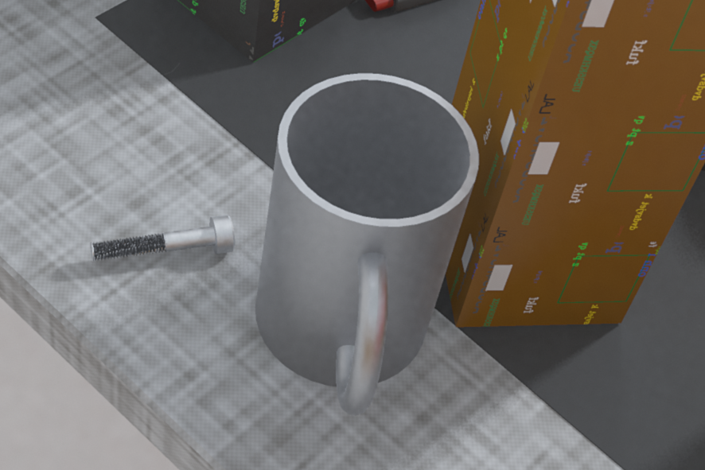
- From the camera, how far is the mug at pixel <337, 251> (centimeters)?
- 45.1 centimetres
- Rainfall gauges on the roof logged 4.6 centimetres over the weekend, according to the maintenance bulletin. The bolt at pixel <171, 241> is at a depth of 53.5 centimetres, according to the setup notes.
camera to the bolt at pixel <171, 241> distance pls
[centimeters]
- 53.5 centimetres
